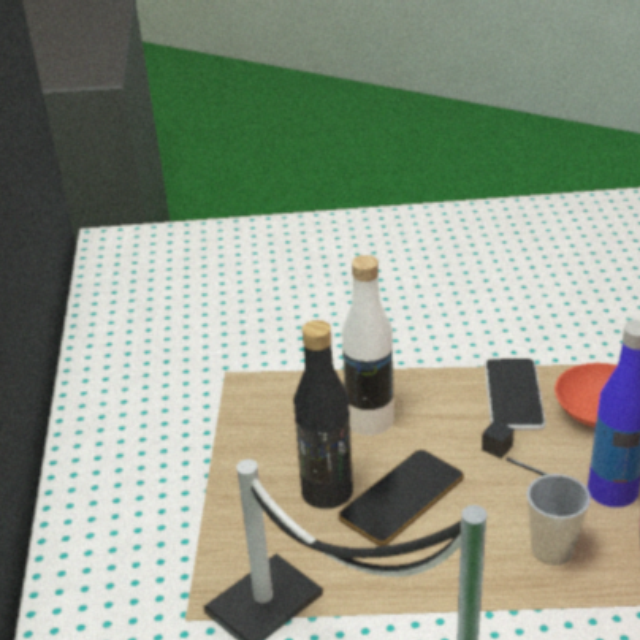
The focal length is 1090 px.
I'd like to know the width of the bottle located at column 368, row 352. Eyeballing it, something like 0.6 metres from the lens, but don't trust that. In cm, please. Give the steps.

Depth: about 126.1 cm
Edges: (342, 345), (391, 344)
Size in the image = sqrt((391 - 342)^2 + (345 - 344)^2) = 49 px
Physical size = depth * size in the image / focal length = 126.1 * 49 / 1090 = 5.7 cm
